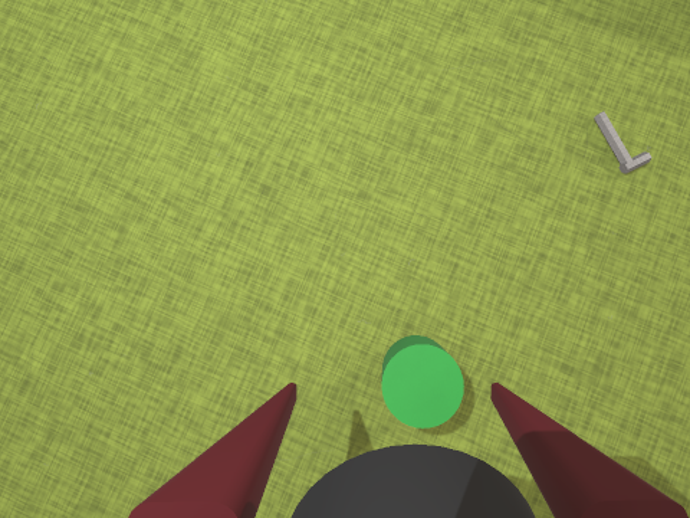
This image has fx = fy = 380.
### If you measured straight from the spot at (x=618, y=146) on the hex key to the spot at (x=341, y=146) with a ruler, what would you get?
19.9 centimeters.

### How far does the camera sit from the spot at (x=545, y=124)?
26.8 centimeters.

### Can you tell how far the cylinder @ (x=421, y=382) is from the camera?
21.9 centimeters.

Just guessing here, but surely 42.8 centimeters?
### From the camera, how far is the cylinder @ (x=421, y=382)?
21.9 centimeters.

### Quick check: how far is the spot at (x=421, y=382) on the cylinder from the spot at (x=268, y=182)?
17.7 centimeters.

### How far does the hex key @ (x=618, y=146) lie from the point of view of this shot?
25.4 centimeters.

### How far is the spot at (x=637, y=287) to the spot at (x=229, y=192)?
30.2 centimeters.

